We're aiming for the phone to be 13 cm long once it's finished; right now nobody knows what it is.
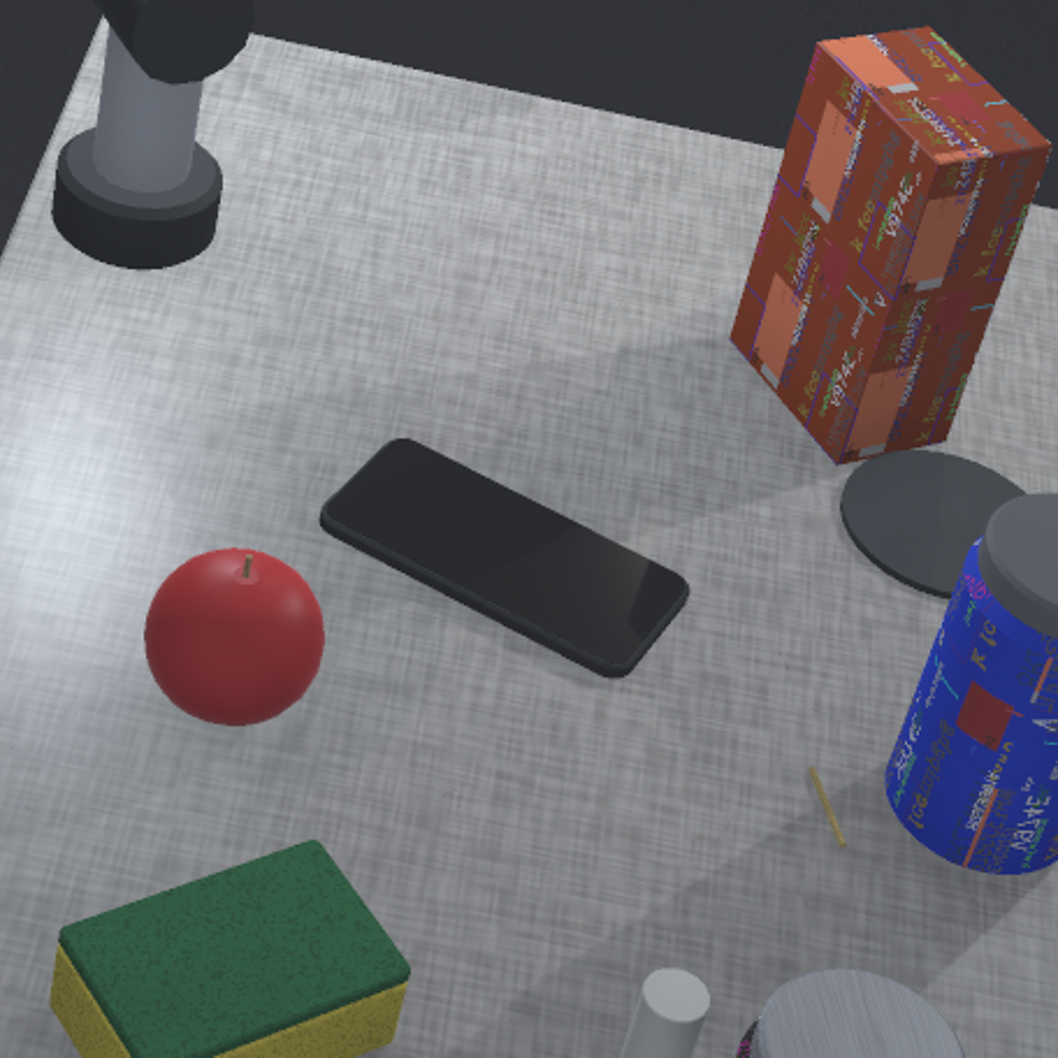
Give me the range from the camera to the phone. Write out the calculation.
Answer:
Real size ~ 14.8 cm
Edges: (352, 479), (660, 635)
Size in the image = sqrt((660 - 352)**2 + (635 - 479)**2) = 345 px
Focal length ~ 2970 px
Distance = focal length * real size / size in the image = 2970 * 14.8 / 345 = 127.4 cm
